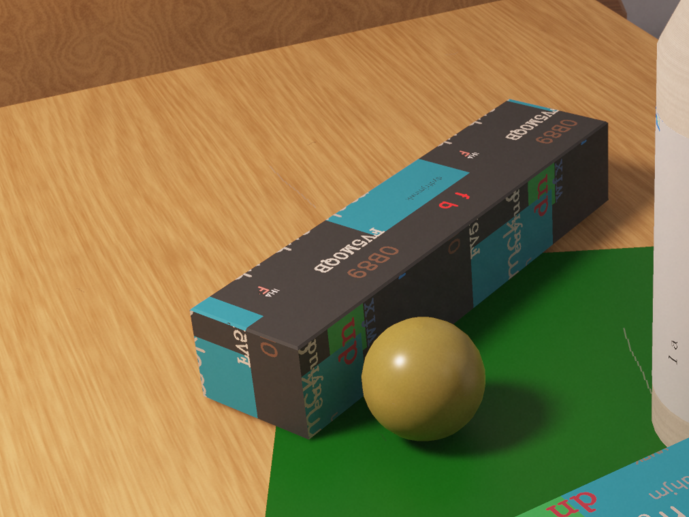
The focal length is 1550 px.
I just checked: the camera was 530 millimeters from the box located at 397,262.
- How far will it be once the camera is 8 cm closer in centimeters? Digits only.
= 45
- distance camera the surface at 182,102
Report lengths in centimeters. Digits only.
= 76
